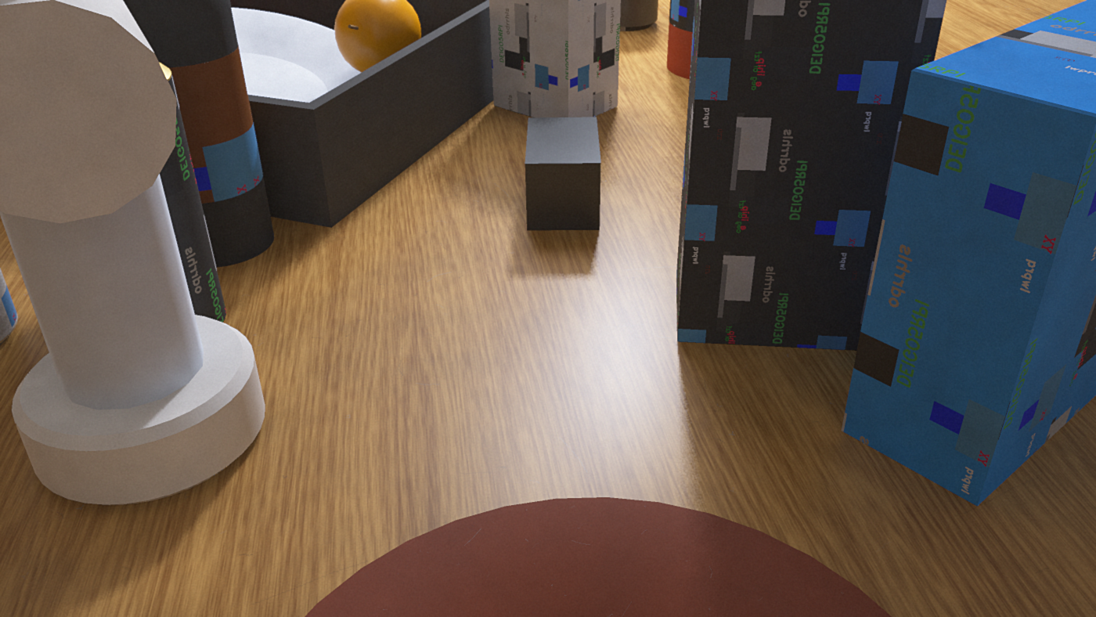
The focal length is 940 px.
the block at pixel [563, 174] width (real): 4.3 centimeters
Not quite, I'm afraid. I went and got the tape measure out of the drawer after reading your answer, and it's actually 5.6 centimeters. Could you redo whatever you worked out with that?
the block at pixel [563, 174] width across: 5.6 centimeters
